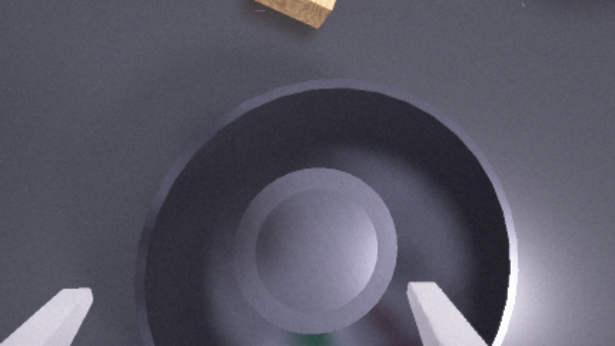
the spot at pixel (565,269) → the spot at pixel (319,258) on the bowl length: 12 centimetres
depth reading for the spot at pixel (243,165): 16 centimetres
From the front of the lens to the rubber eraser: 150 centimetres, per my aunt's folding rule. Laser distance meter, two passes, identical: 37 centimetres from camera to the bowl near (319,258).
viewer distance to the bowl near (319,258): 37 centimetres
